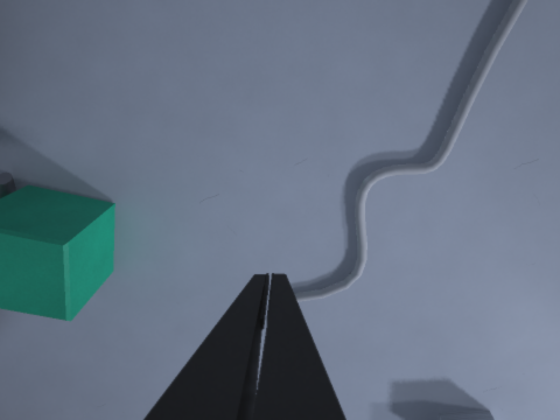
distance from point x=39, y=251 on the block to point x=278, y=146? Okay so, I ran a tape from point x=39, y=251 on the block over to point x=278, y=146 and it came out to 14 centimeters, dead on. 14 centimeters.
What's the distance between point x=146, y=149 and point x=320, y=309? 16.5 centimeters.
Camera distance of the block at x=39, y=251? 19.1 centimeters.
